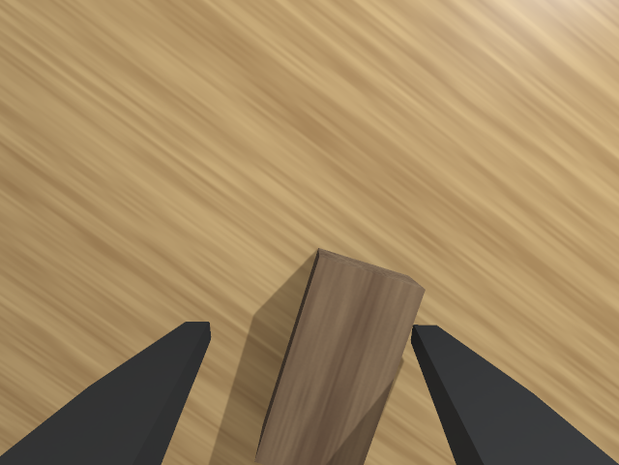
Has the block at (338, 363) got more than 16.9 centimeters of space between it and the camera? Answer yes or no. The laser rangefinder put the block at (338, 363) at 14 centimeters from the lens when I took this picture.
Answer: No.
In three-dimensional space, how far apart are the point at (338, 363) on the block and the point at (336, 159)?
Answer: 8.8 centimeters.
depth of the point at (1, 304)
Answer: 16.4 centimeters.
